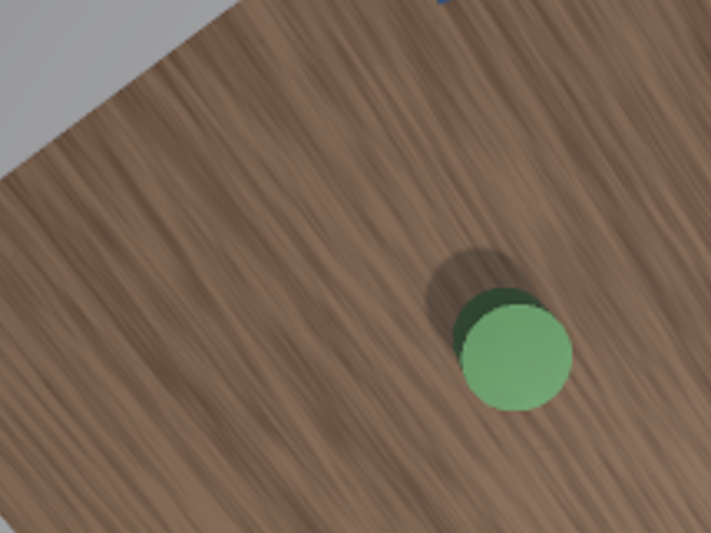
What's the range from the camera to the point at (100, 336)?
39.8 cm.

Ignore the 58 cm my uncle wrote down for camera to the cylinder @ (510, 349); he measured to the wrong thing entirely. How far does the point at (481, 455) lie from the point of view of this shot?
40.8 cm.

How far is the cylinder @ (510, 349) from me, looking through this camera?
36.7 cm.

